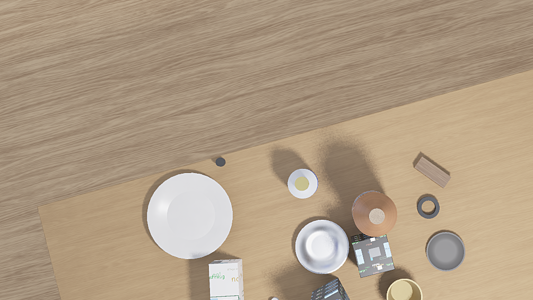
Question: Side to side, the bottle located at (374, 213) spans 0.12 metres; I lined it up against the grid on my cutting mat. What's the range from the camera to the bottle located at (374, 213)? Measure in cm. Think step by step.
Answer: Real size = 12.0 cm (as stated)
Edge pixels: (352, 213), (396, 213)
Size in pixels = 396 − 352 = 44 px
Focal length ≈ 950 px
Depth = focal length × real size / size in pixels = 950 × 12.0 / 44 = 259.1 cm
